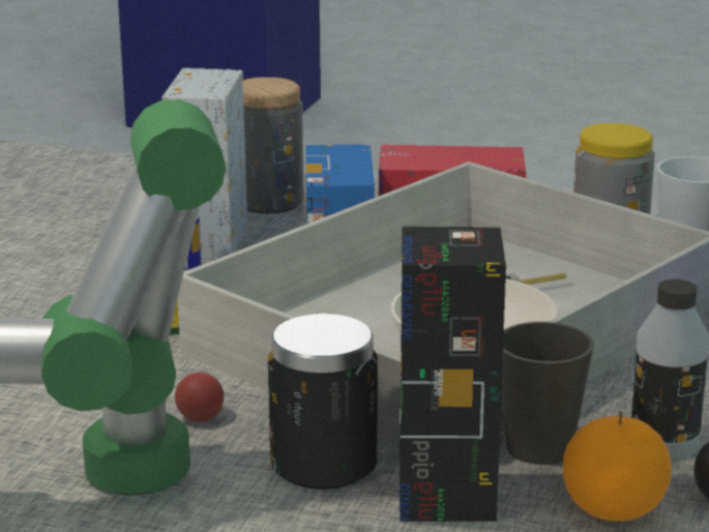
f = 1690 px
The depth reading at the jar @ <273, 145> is 1.76 m.
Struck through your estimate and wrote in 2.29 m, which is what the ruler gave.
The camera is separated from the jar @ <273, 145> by 2.29 m.
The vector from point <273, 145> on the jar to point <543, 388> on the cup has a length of 0.77 m.
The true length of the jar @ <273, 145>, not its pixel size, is 0.19 m.
